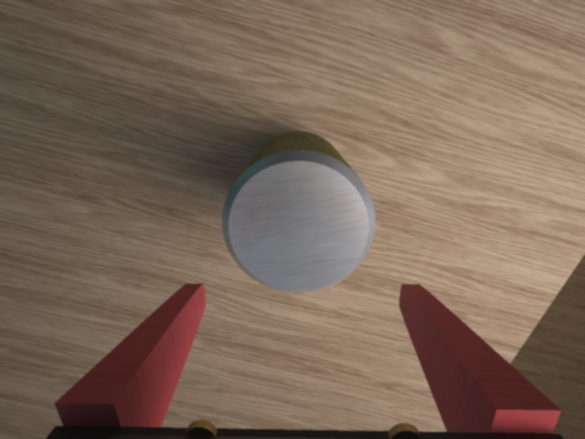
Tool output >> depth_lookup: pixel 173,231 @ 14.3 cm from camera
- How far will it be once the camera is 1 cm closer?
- 13.3 cm
